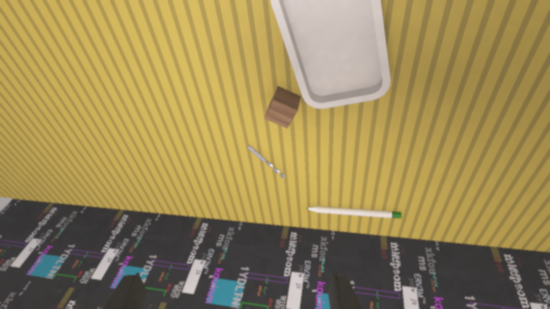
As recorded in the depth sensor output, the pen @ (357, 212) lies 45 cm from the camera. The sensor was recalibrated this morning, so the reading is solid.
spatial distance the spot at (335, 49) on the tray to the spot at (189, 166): 27 cm
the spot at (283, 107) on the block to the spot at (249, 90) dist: 5 cm
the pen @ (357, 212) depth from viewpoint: 45 cm
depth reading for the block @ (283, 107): 32 cm
